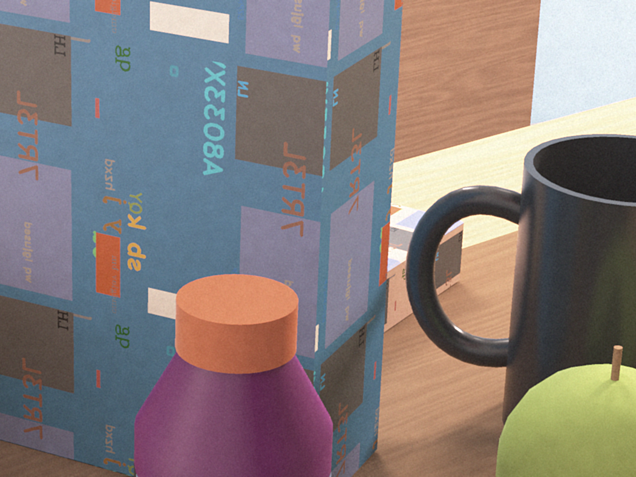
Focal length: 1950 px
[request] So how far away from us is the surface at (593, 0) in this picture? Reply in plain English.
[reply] 378.1 centimetres.
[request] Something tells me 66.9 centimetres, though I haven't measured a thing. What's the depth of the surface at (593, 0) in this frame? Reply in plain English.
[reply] The camera is 378.1 centimetres from the surface at (593, 0).
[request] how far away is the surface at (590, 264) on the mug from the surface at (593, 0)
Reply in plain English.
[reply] ~323.5 centimetres
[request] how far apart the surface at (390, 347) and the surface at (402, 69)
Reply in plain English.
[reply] Around 267.8 centimetres.
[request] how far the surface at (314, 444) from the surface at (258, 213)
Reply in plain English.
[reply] roughly 10.7 centimetres
